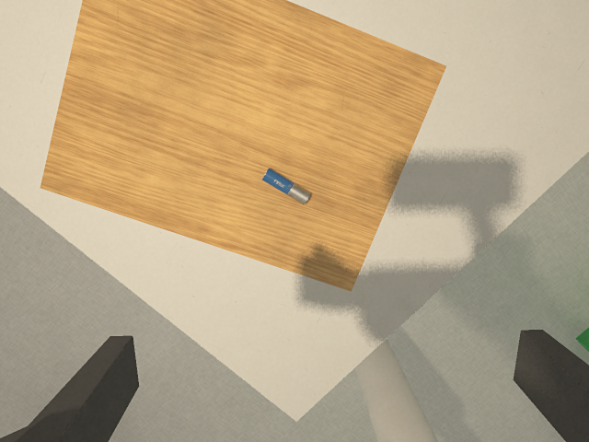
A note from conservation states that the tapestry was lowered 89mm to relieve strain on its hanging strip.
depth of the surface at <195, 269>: 431mm
